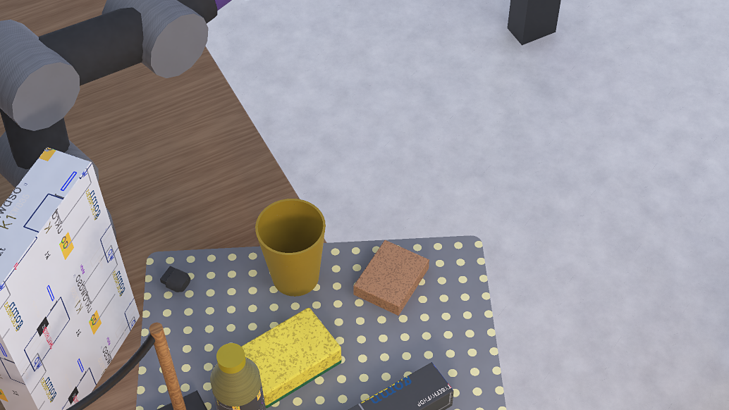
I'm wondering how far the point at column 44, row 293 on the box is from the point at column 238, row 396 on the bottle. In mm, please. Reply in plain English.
Roughly 232 mm in a straight line.
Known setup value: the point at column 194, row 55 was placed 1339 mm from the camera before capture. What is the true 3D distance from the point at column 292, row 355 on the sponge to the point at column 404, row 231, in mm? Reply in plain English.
It comes to 1231 mm.
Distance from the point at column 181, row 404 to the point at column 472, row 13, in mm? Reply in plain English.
Straight line: 1940 mm.
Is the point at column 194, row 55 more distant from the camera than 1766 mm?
no
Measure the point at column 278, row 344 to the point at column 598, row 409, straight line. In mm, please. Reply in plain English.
I get 1116 mm.
